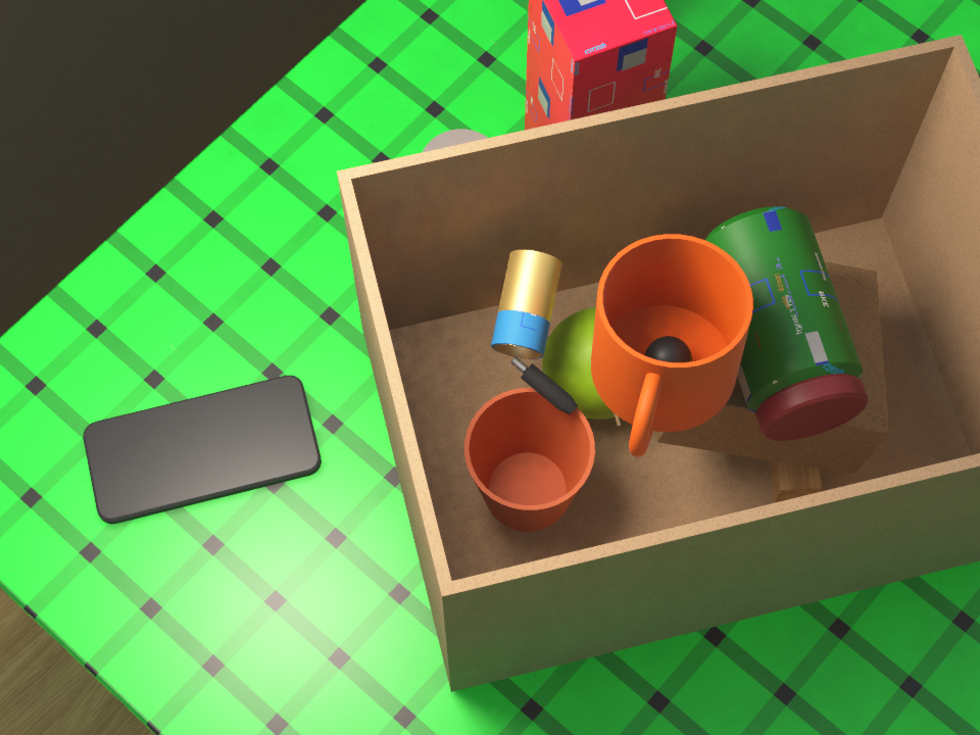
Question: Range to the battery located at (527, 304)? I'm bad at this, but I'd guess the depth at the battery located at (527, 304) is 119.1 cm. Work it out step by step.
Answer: Real size ~ 3.2 cm
Endpoints: (501, 299), (552, 309)
Apparent size = sqrt((552 - 501)**2 + (309 - 299)**2) = 52 px
Focal length ~ 1800 px
Distance = focal length * real size / apparent size = 1800 * 3.2 / 52 = 110.8 cm
